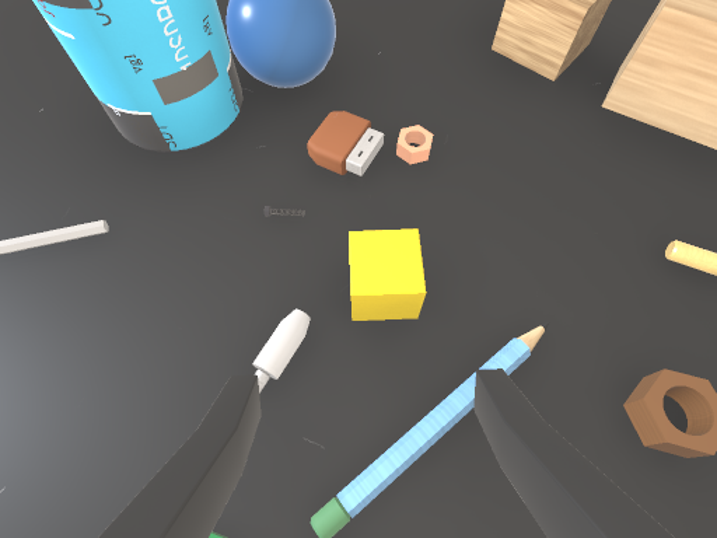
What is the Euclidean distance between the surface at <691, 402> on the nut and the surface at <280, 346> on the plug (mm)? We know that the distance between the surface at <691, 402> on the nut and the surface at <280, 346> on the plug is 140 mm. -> 140 mm
